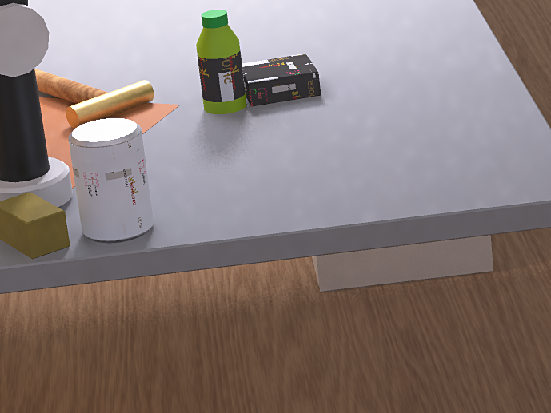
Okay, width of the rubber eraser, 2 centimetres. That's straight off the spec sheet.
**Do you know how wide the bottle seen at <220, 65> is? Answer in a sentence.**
The true width of the bottle seen at <220, 65> is 5 centimetres.

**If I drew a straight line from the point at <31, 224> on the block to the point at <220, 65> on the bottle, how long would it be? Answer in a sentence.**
The vector from the point at <31, 224> on the block to the point at <220, 65> on the bottle has a length of 42 centimetres.

